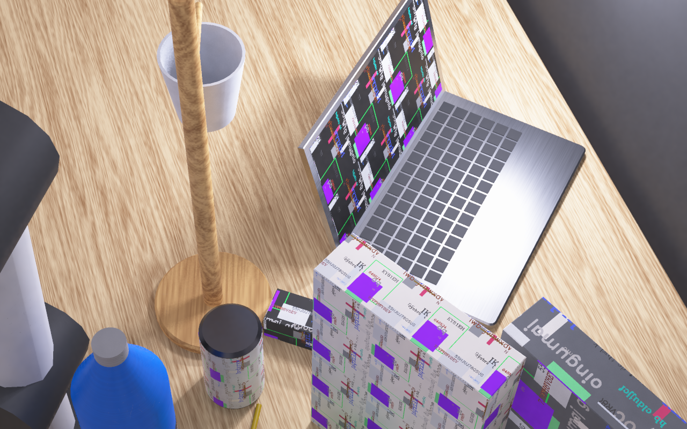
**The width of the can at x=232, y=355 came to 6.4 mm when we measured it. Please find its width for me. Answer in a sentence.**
About 6.4 centimeters, going by the photo. Is 6.4 mm a typo?

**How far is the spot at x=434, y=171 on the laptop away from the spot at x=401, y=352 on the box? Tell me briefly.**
Roughly 49 centimeters.

